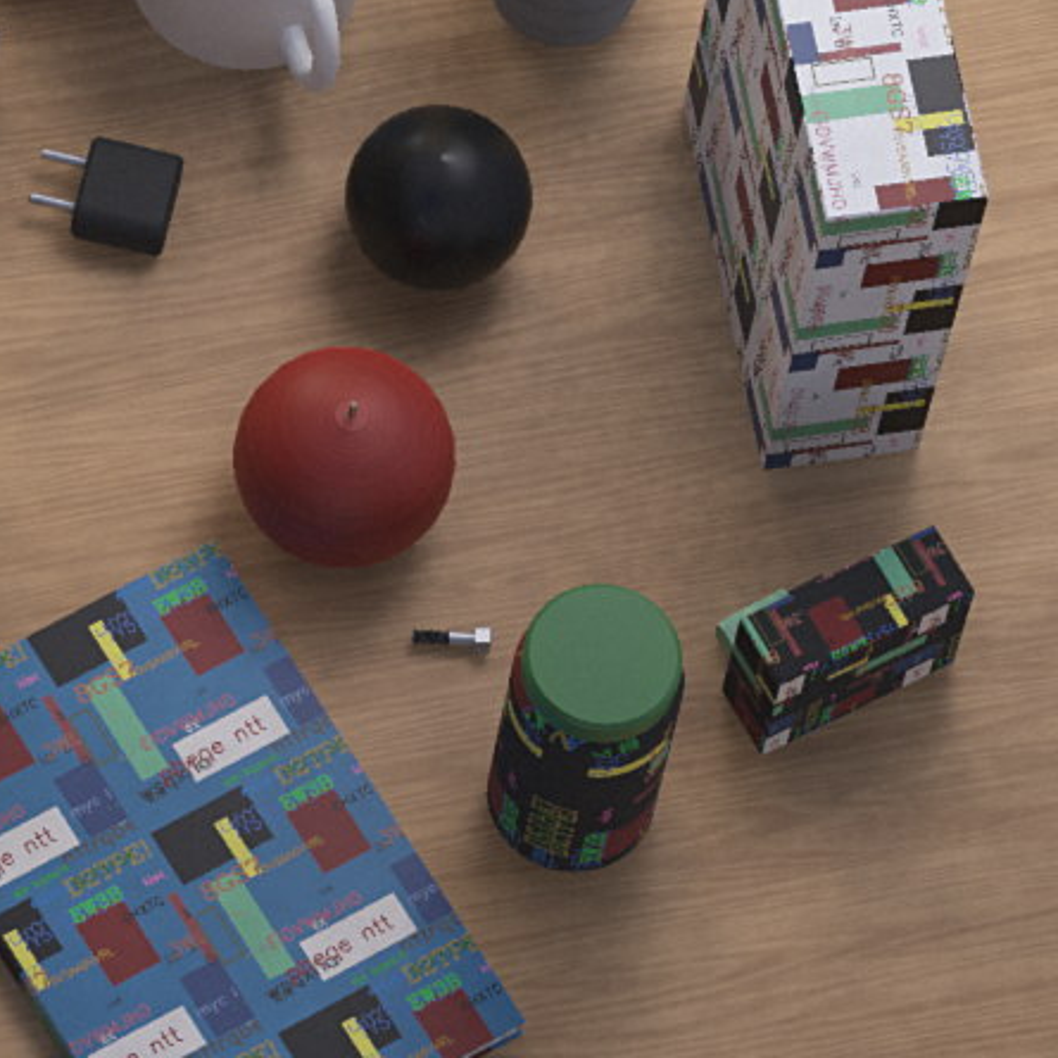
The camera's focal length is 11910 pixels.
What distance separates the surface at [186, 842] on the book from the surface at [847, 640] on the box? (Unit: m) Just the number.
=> 0.25
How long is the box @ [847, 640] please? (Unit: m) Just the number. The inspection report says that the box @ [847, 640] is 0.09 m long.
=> 0.09
